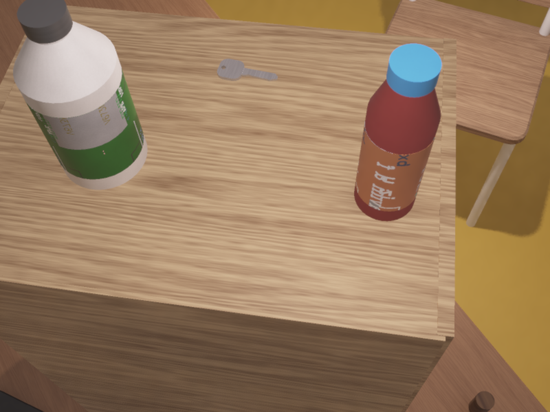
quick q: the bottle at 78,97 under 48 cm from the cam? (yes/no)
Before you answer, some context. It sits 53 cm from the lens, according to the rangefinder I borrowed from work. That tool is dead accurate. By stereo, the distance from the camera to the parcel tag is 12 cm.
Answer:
no
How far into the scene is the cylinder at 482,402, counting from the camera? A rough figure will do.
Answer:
118 cm
